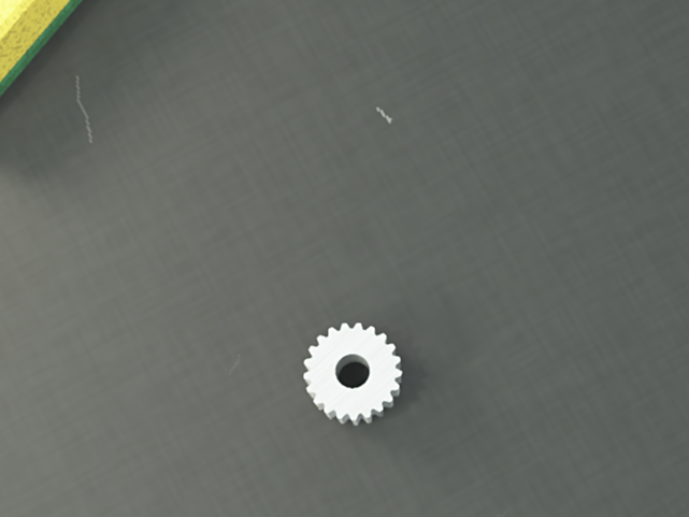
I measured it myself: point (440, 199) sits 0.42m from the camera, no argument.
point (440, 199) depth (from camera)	0.42m
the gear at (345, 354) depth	0.39m
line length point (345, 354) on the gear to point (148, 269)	0.078m
